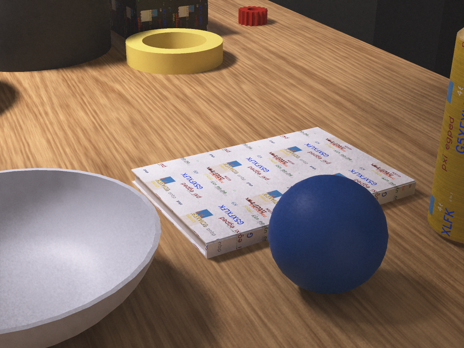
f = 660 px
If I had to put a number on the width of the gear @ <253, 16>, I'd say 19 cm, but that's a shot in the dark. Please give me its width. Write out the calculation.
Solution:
Distance from the camera ≈ 94.4 cm
Opposite edges: (238, 16), (266, 16)
Apparent size = 266 - 238 = 28 px
True size = distance from the camera × apparent size / focal length = 94.4 × 28 / 660 = 4.0 cm
